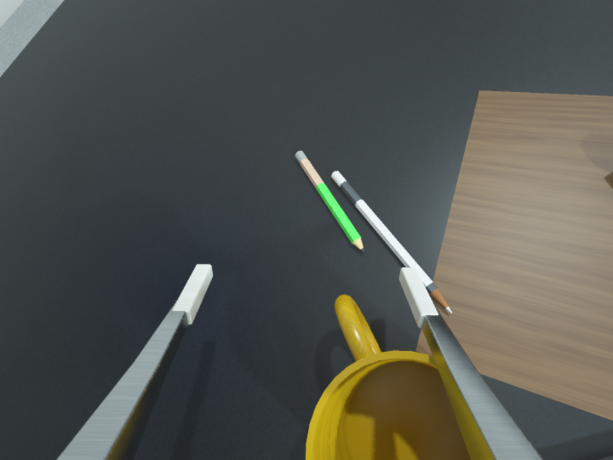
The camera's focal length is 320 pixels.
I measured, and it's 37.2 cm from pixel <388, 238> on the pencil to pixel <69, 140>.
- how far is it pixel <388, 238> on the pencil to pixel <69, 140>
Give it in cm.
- 37.2 cm
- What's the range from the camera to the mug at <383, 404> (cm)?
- 17.7 cm
